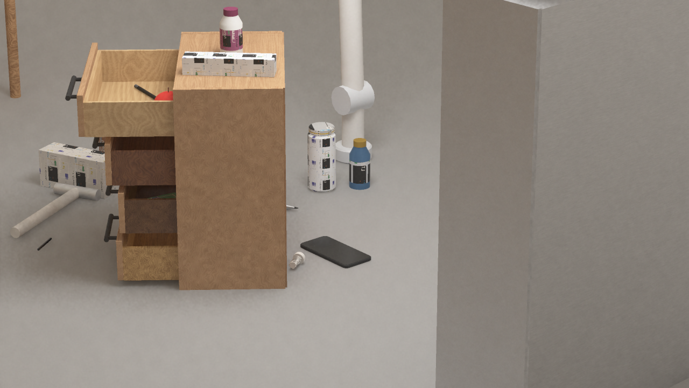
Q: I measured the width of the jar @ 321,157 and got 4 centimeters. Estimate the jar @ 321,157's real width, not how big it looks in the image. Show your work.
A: Physical size = 4.0 cm (from the question)
There's nothing to calculate: the width is 4.0 cm.
